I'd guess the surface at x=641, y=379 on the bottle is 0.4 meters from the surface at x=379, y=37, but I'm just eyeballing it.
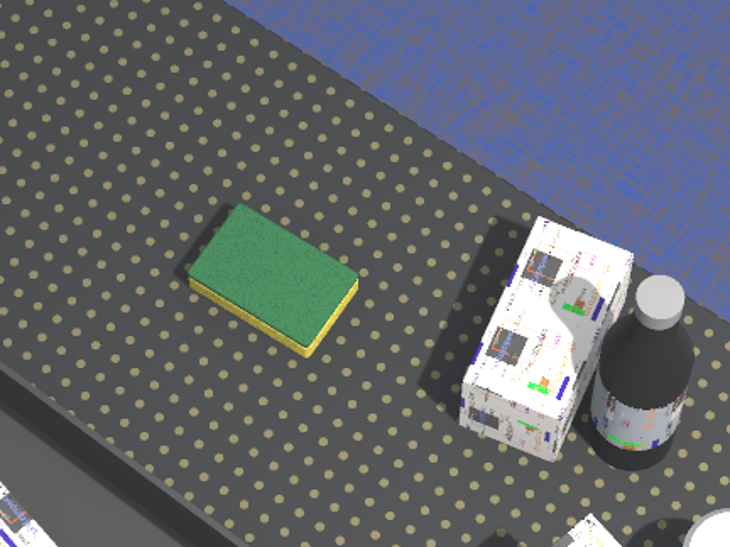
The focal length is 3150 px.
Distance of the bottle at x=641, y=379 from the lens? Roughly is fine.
2 meters

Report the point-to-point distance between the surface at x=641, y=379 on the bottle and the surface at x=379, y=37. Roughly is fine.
1.4 meters

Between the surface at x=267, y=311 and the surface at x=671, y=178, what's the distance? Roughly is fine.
1.2 meters

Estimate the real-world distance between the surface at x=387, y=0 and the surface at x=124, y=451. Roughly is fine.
1.3 meters

